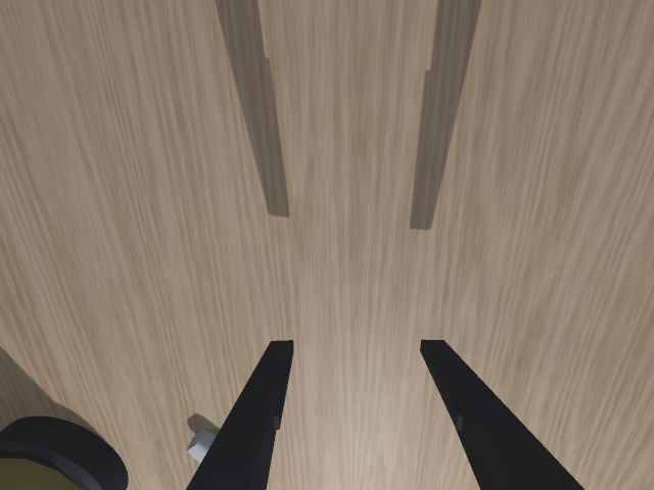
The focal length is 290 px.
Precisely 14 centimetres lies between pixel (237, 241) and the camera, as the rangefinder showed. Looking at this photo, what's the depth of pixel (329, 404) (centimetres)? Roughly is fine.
17 centimetres
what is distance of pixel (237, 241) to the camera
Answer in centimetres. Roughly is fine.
14 centimetres
